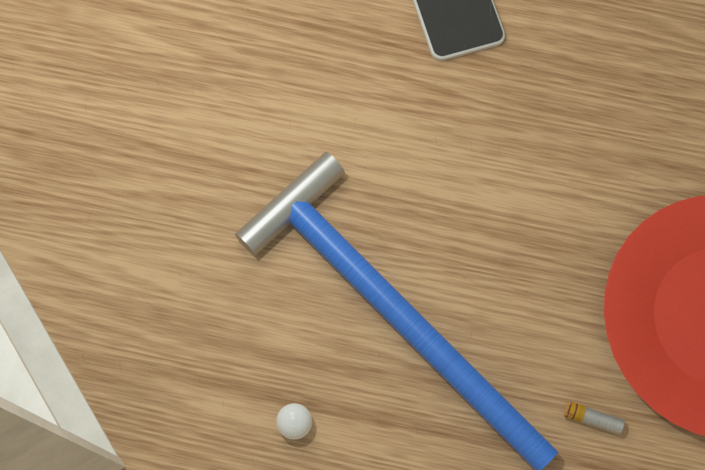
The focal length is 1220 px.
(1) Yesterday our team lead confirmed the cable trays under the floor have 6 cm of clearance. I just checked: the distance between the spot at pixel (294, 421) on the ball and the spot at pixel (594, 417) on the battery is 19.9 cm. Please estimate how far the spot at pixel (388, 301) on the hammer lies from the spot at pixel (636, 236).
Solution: 17.9 cm
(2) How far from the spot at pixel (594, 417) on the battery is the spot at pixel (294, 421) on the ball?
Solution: 19.9 cm
